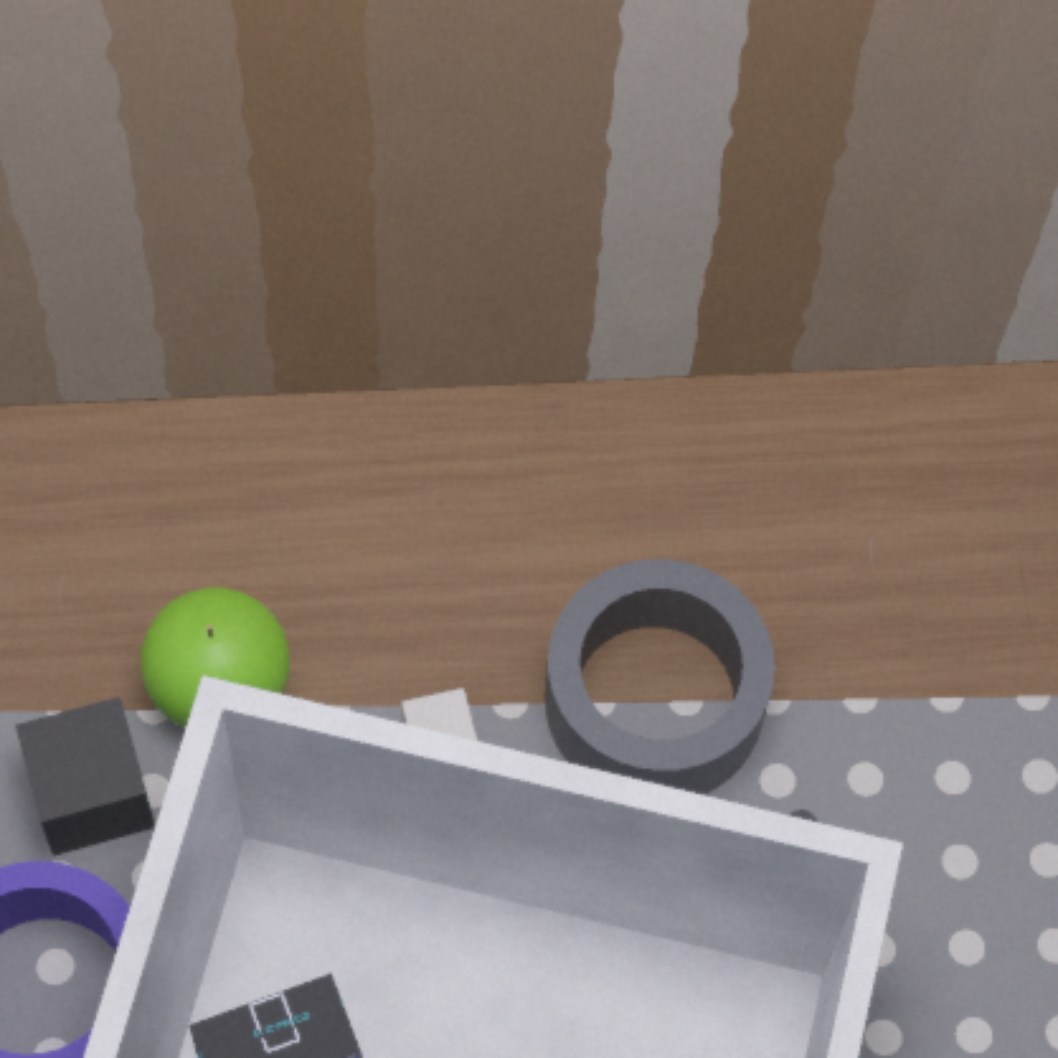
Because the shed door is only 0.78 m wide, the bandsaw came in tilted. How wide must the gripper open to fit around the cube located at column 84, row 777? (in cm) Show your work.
Depth ≈ 141.6 cm
Opposite edges: (34, 790), (137, 762)
Size in the image = √((137 − 34)² + (790 − 762)²) = 107 px
Focal length ≈ 3130 px
Actual size = depth × size in the image ÷ focal length = 141.6 × 107 ÷ 3130 = 4.8 cm
